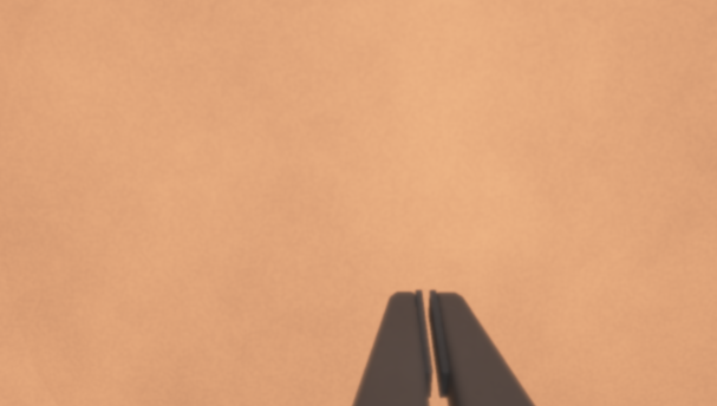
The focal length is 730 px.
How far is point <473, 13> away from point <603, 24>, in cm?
~2.2 centimeters.
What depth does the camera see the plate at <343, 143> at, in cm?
~12.7 centimeters.
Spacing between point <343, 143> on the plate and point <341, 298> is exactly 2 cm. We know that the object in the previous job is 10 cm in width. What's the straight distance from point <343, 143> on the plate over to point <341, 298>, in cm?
2 centimeters.
